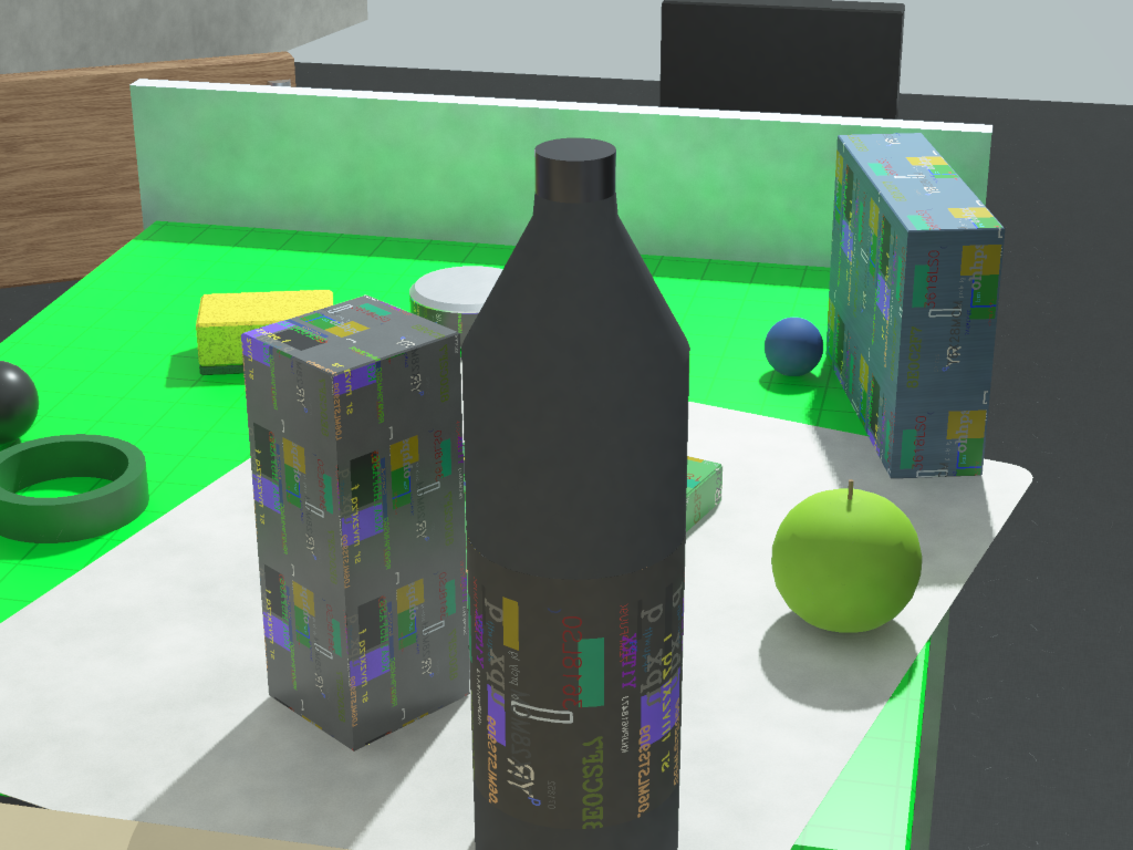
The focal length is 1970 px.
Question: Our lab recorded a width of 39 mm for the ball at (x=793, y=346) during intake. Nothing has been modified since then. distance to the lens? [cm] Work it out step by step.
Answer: True size ≈ 3.9 cm (from the question)
Endpoints: (773, 367), (814, 325)
Size in pixels = √((814 − 773)² + (367 − 325)²) = 59 px
Distance = focal length × true size ÷ size in pixels = 1970 × 3.9 ÷ 59 = 130.2 cm
